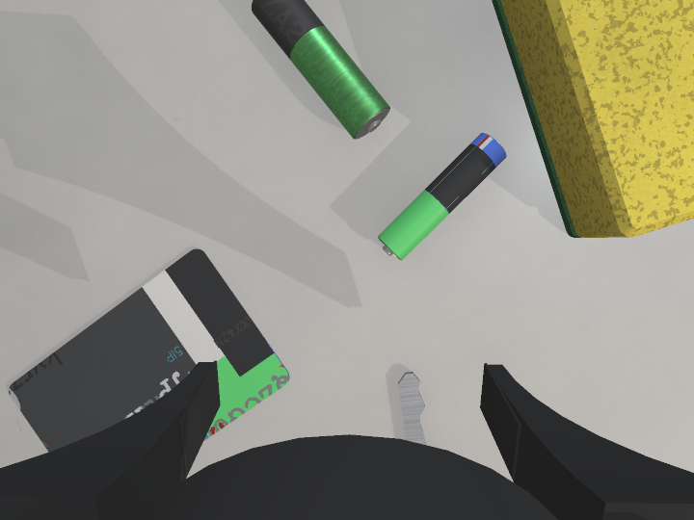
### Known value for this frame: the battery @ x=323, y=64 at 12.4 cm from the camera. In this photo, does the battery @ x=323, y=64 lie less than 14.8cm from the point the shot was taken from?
yes

